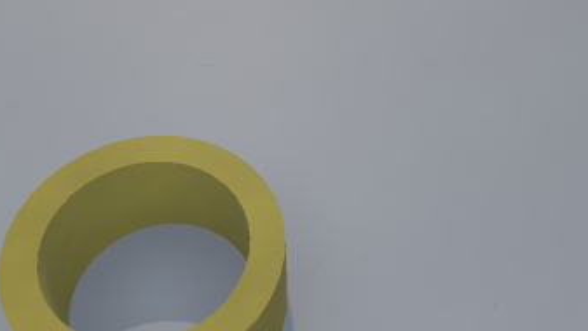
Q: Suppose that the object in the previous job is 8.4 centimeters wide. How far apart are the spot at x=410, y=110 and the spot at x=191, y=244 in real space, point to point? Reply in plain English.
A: Looks like 13 centimeters.
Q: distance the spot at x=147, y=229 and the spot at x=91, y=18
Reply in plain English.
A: It's about 14.2 centimeters.
